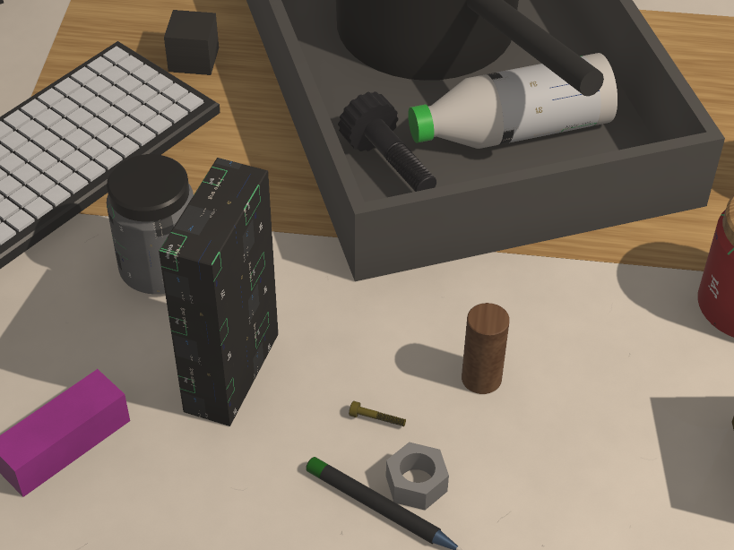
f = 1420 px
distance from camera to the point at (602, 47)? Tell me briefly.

129 cm.

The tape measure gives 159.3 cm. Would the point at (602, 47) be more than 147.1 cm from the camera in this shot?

yes

